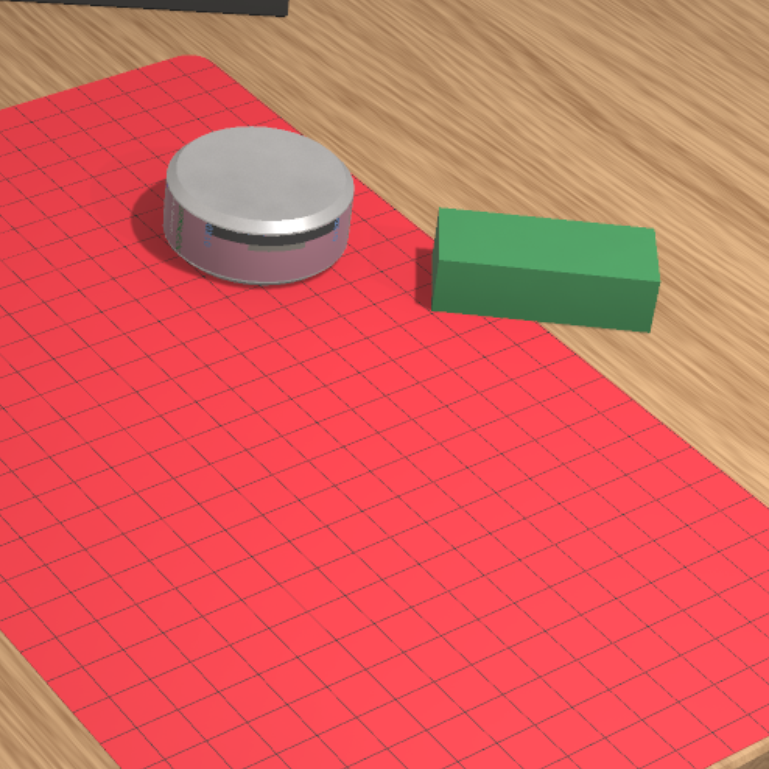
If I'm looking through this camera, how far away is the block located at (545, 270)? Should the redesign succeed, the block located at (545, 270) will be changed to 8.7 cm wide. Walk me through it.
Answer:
Actual size: about 4.8 cm
Opposite edges: (540, 321), (551, 218)
Size in pixels = sqrt((551 - 540)^2 + (321 - 218)^2) = 104 px
Focal length: about 2730 px
Distance from the camera = focal length * actual size / size in pixels = 2730 * 4.8 / 104 = 126.0 cm
